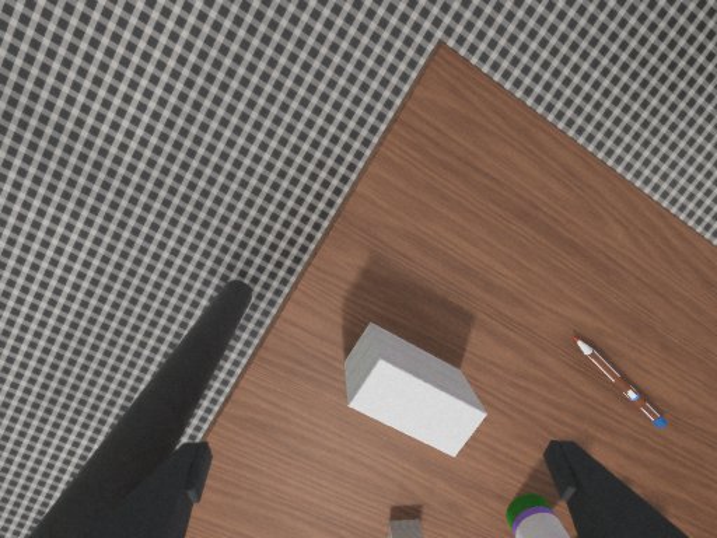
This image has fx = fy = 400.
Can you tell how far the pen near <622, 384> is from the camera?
around 0.36 m

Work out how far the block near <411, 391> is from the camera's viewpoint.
around 0.28 m

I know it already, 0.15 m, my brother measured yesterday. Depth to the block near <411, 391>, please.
0.15 m

